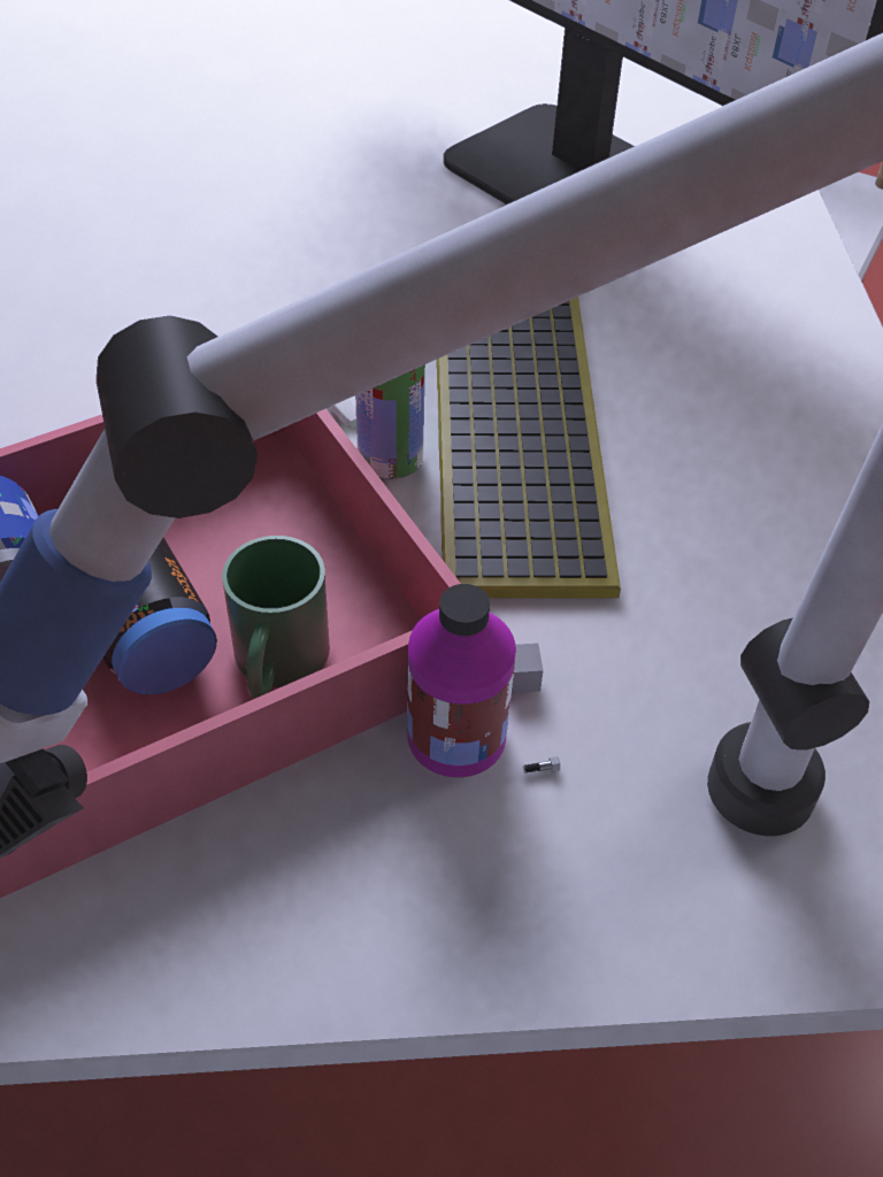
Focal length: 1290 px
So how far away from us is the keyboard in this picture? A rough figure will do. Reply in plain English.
That's 102 cm.

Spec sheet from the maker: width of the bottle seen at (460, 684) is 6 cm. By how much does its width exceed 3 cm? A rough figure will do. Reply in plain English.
That comes to 3 cm.

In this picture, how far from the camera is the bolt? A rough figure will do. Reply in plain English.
The camera is 80 cm from the bolt.

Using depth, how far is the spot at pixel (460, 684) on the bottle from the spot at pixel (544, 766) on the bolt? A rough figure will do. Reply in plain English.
10 cm

